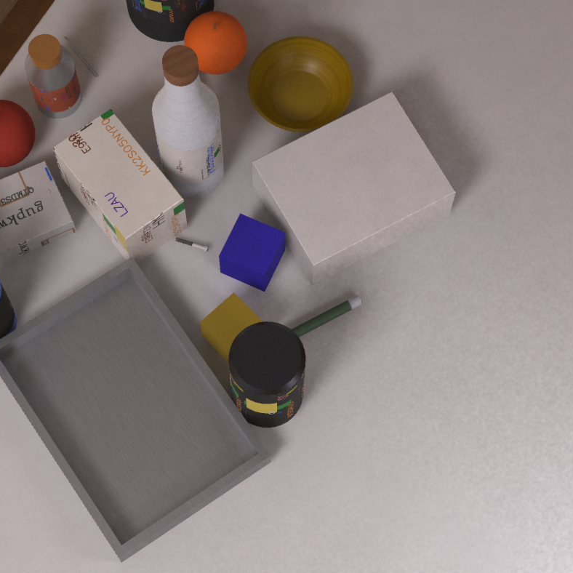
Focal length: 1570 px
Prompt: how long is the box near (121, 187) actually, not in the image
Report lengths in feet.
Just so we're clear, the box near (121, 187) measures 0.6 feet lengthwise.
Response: 0.6 feet

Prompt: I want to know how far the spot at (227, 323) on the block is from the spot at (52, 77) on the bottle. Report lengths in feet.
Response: ~1.3 feet

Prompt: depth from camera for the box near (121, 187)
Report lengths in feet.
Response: ~6.5 feet

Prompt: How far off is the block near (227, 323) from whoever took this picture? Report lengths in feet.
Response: ~6.5 feet

